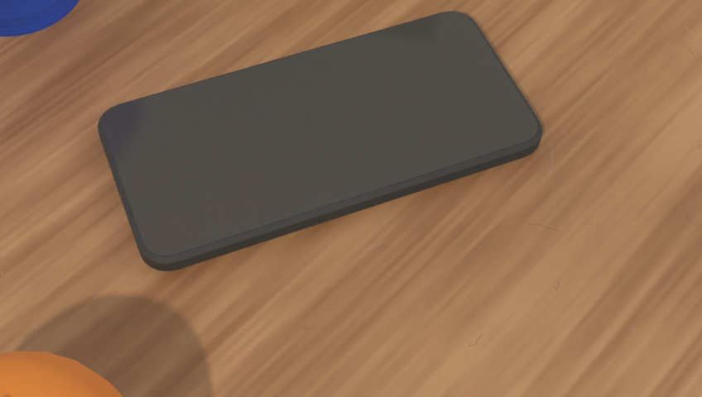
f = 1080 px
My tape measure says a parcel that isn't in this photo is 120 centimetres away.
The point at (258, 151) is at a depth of 38.3 centimetres.
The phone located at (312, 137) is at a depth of 38.7 centimetres.
